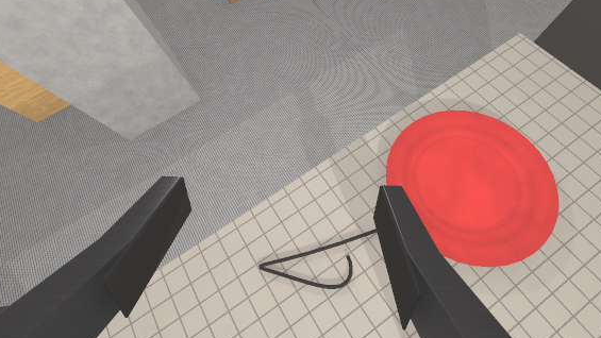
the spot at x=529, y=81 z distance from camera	0.433 meters
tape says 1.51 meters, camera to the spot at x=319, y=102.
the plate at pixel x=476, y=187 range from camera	0.378 meters
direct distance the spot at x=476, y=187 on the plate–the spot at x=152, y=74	1.433 meters
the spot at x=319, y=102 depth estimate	1.51 meters
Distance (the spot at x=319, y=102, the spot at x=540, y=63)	1.133 meters
